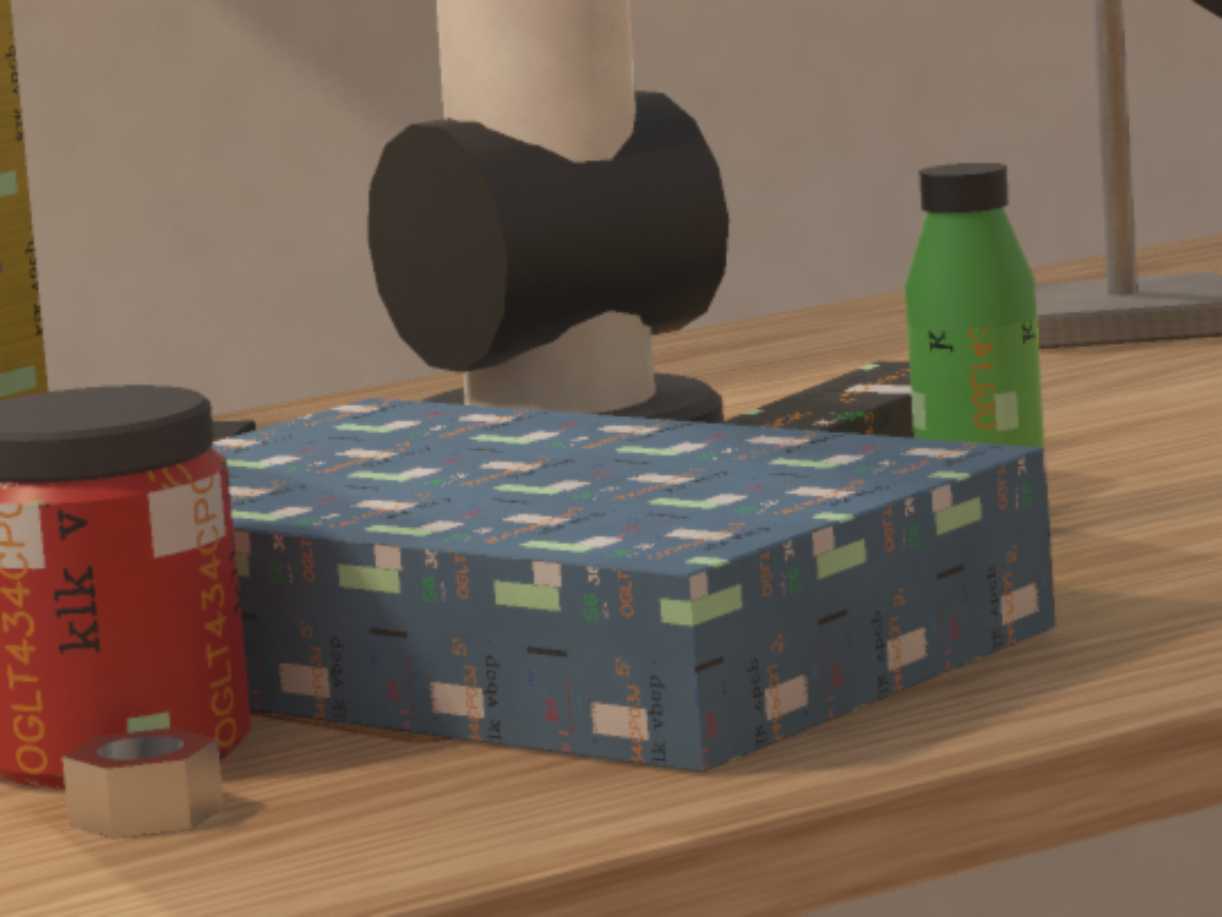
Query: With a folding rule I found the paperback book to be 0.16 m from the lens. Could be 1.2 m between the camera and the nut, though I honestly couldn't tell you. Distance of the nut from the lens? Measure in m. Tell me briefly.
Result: About 1.24 m.
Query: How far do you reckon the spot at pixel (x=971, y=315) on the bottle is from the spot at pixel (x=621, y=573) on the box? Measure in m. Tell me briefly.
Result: Around 0.28 m.
